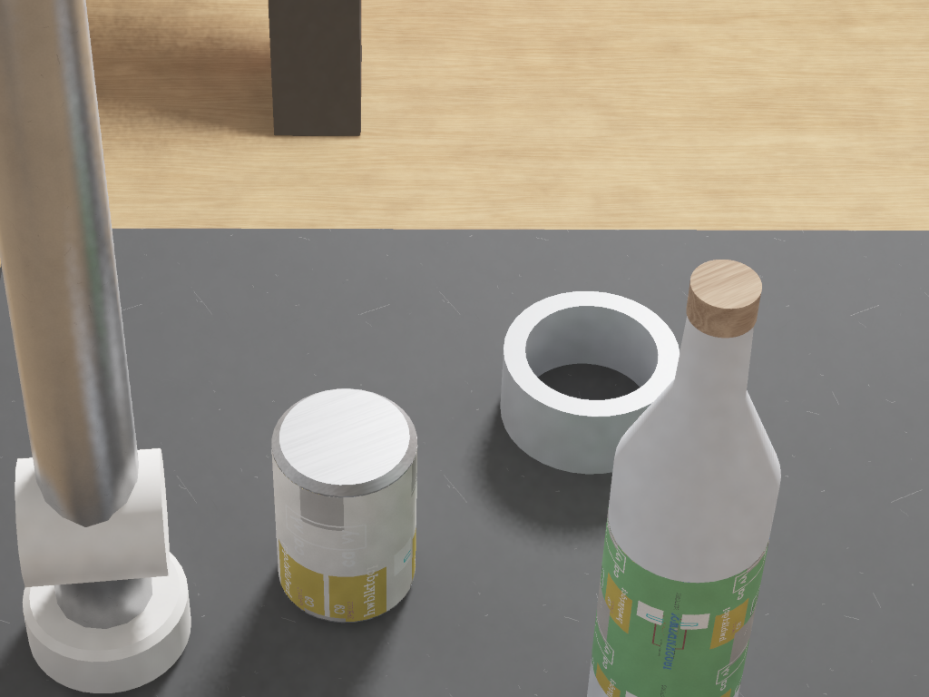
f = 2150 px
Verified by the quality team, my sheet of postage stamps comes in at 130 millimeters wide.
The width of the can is 72 millimeters.
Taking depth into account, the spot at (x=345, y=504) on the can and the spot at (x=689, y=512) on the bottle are 200 millimeters apart.
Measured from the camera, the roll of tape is 1269 millimeters away.
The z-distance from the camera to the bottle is 947 millimeters.
